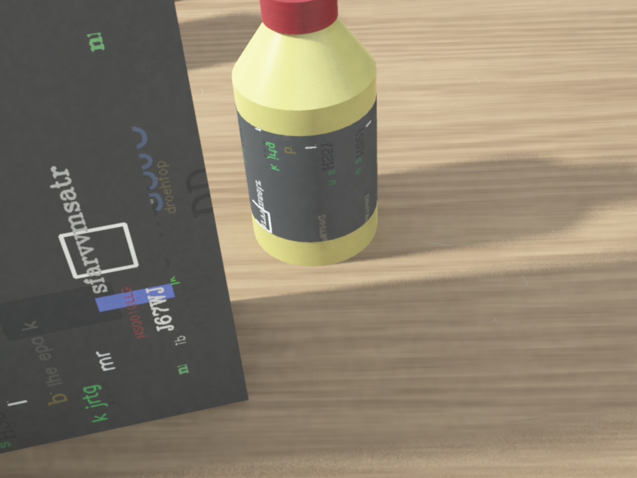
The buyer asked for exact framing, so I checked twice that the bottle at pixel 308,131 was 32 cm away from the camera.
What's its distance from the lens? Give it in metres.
0.32 meters
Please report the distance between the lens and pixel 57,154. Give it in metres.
0.226 meters
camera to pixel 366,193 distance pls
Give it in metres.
0.358 meters
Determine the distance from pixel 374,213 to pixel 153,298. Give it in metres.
0.136 meters
